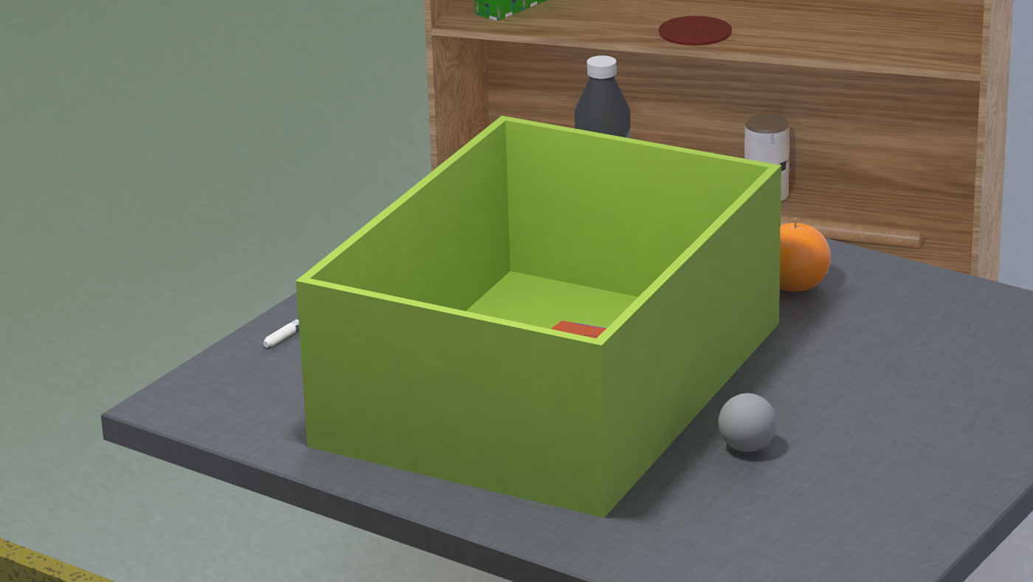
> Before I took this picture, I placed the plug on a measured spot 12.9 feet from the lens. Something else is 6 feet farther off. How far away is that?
18.9 feet
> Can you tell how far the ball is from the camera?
~11.8 feet
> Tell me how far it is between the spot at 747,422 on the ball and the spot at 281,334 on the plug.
~2.3 feet
